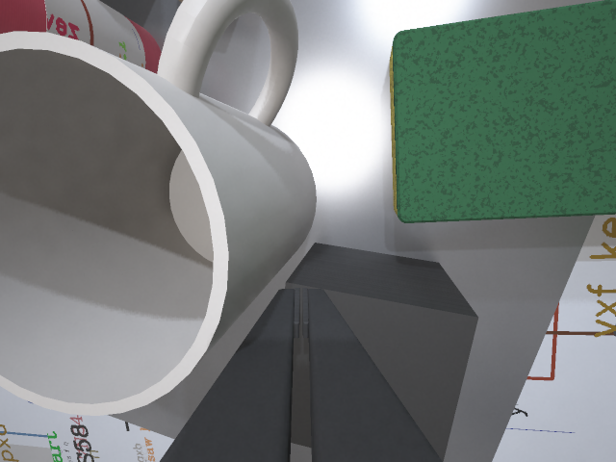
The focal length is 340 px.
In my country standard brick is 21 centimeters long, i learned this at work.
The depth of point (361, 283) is 11.9 centimeters.
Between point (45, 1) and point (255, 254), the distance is 10.9 centimeters.
